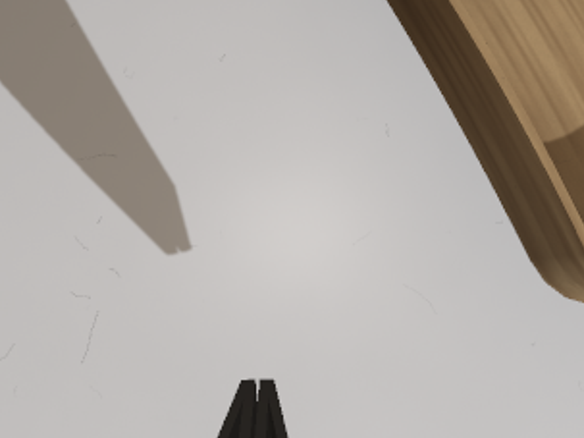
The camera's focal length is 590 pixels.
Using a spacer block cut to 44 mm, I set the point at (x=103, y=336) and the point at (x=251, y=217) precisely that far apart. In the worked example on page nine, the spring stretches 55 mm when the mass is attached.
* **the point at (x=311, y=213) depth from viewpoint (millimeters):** 136
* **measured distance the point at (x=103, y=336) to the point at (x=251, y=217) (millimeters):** 44
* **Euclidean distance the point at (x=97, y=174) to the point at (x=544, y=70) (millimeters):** 117
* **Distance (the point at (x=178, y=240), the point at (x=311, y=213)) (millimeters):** 31
